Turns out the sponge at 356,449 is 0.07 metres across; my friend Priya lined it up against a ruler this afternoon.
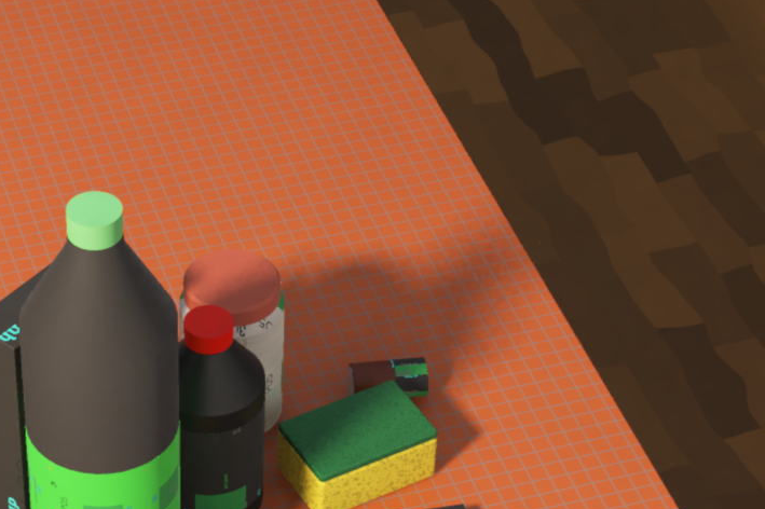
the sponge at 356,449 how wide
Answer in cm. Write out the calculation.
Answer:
Real size ≈ 7.0 cm (given)
There's nothing to calculate: the width is 7.0 cm.
